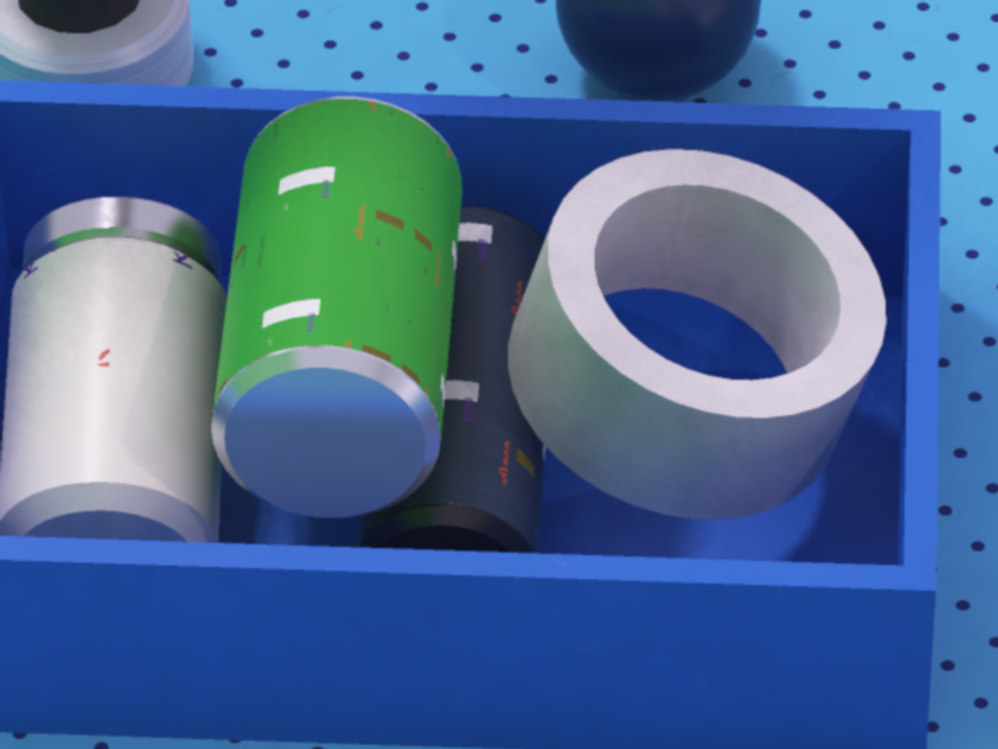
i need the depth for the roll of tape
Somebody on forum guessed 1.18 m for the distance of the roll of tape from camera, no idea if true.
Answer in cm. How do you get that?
Physical size ≈ 10.2 cm
Opposite edges: (537, 263), (852, 406)
Size in the image = √((852 − 537)² + (406 − 263)²) = 346 px
Focal length ≈ 5940 px
Depth = focal length × physical size ÷ size in the image = 5940 × 10.2 ÷ 346 = 175.1 cm
